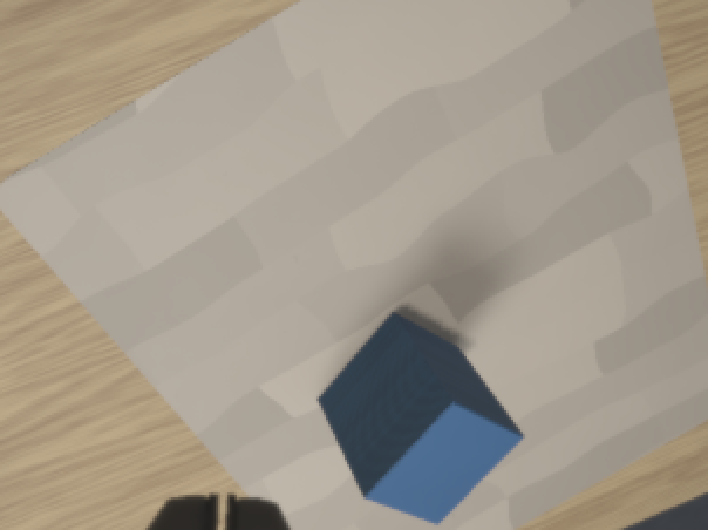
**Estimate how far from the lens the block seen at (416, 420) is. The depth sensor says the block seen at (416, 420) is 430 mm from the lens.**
430 mm

